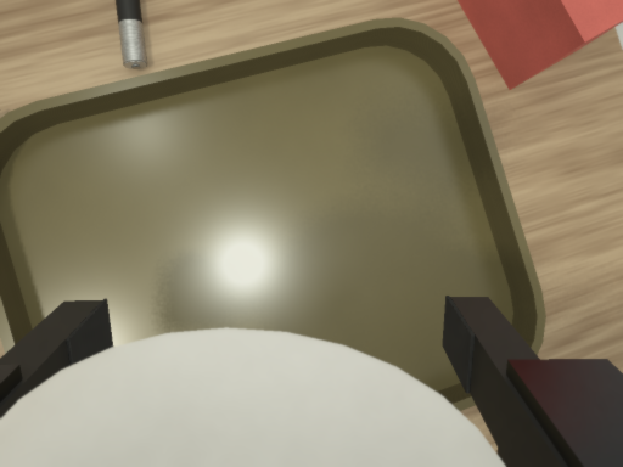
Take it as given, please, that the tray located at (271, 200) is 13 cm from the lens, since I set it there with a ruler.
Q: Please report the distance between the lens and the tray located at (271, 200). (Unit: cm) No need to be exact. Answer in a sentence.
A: In camera coordinates, the tray located at (271, 200) has a depth of 13 cm.
